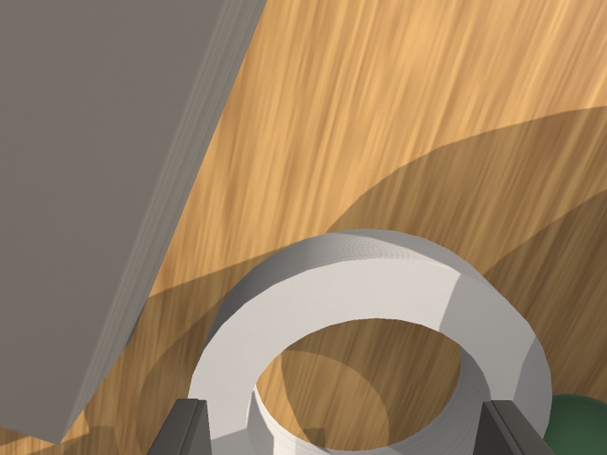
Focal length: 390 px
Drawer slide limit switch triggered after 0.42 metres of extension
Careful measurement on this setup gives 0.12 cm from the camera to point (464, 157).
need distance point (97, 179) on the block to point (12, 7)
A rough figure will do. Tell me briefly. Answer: About 0.03 metres, straight-line.
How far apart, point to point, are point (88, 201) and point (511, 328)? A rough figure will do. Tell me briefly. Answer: Somewhere around 0.11 metres.
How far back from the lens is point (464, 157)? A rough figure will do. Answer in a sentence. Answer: That 0.12 cm doesn't fit this picture. I'd estimate 0.12 metres.
